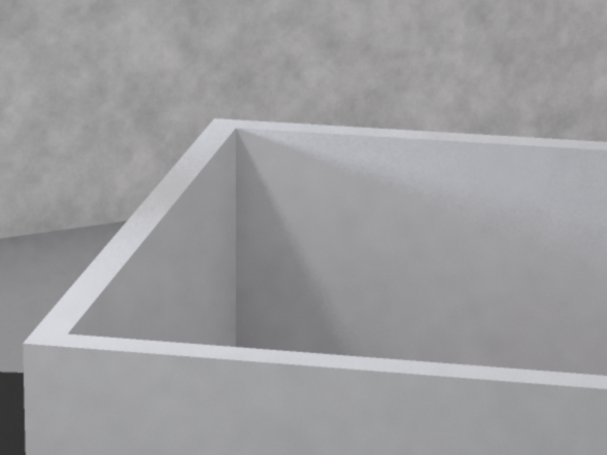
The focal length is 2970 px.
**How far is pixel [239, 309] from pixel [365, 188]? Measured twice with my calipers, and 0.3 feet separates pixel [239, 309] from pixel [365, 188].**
0.3 feet

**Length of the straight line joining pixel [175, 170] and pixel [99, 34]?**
13 feet

